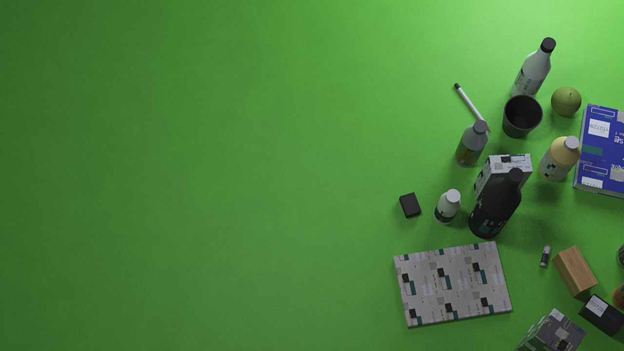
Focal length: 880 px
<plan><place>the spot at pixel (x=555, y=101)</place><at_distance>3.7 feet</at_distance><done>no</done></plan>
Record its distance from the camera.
That's 6.7 feet.
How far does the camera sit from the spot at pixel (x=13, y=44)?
Approximately 6.9 feet.
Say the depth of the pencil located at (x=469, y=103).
6.8 feet, roughly.
